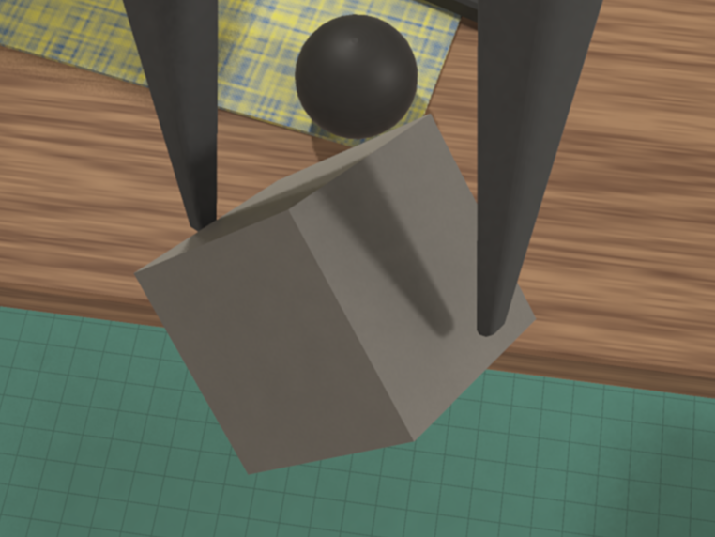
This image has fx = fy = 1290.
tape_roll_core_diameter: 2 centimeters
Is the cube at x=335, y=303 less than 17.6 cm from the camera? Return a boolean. false
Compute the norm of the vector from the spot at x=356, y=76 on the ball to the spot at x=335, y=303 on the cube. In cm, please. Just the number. 33.7
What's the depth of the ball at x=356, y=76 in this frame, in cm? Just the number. 56.5
